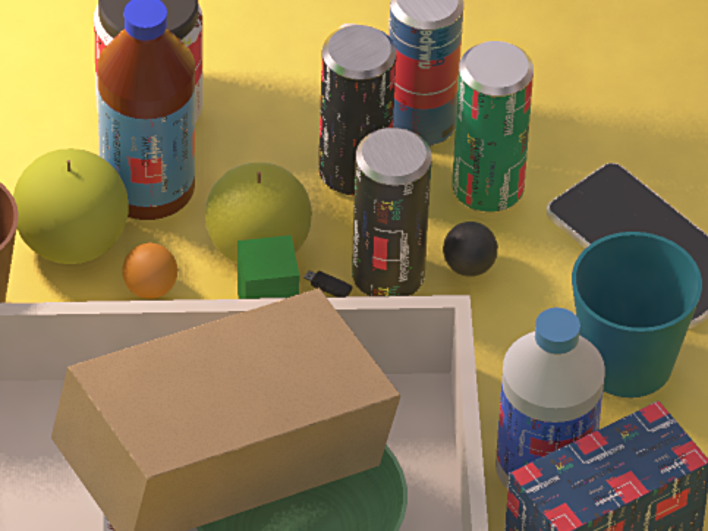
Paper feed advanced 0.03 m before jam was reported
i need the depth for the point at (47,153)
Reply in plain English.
That's 3.37 m.
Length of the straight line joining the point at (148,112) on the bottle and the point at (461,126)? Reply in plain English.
Estimated: 0.23 m.
